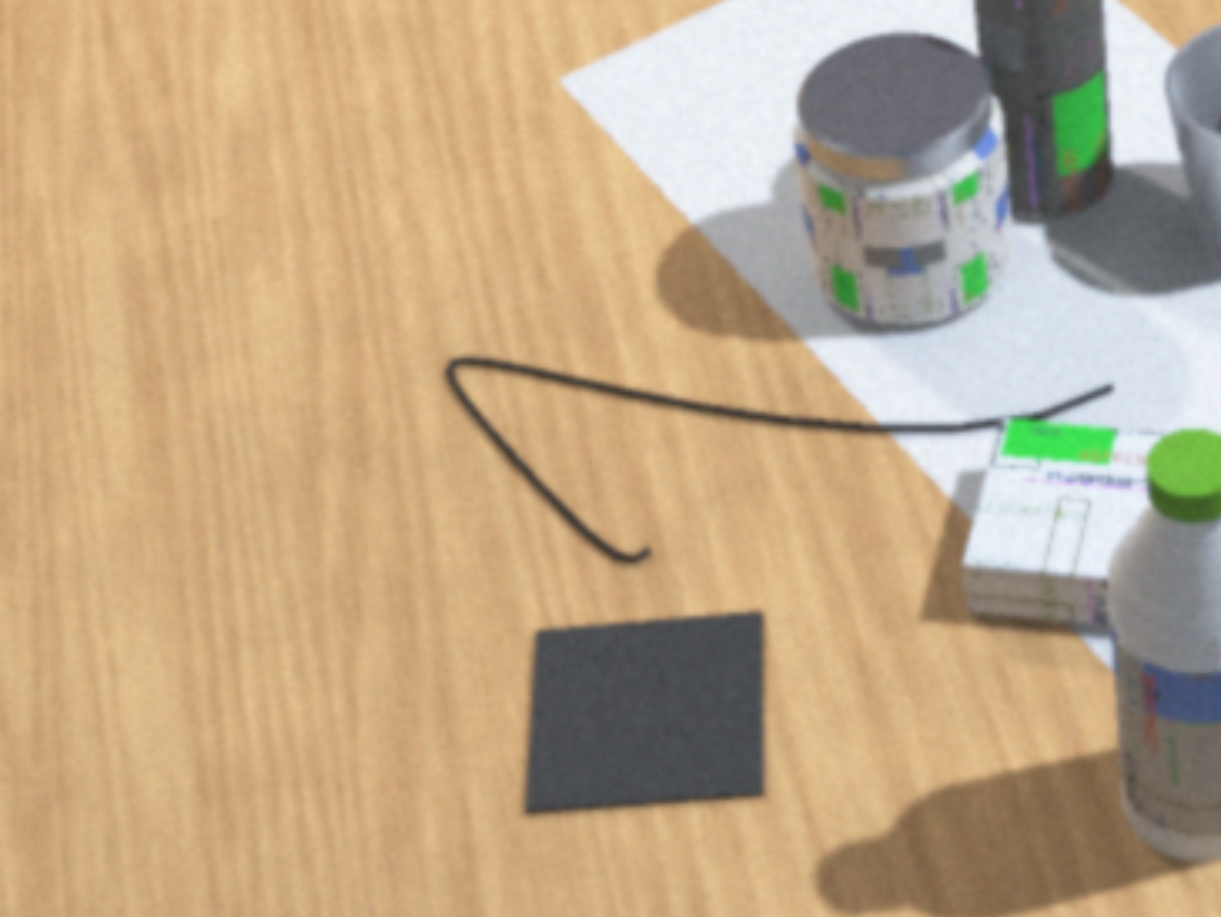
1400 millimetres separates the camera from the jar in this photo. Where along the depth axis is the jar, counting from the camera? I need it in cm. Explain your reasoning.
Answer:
Distance from the camera ≈ 140.0 cm (your figure)
There's nothing to calculate: the depth is 140.0 cm.
